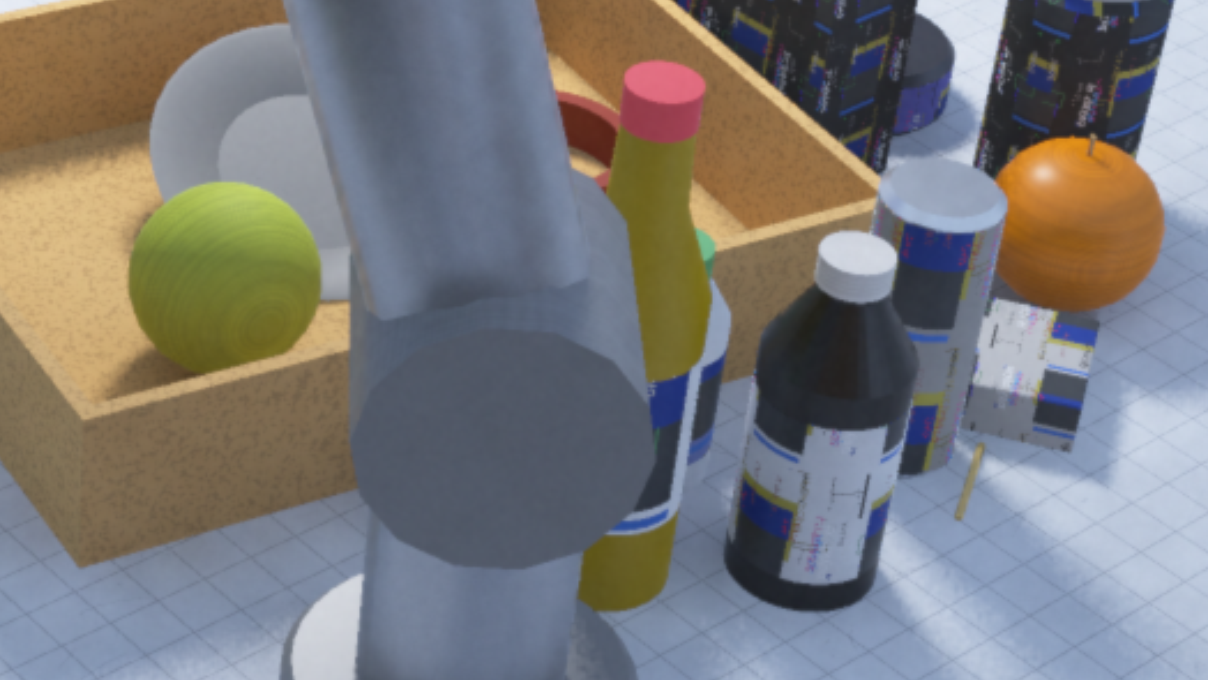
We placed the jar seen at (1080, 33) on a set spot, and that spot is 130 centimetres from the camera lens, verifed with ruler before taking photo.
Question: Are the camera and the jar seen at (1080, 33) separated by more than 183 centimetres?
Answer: No.

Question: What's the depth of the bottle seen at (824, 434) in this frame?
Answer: Approximately 111 centimetres.

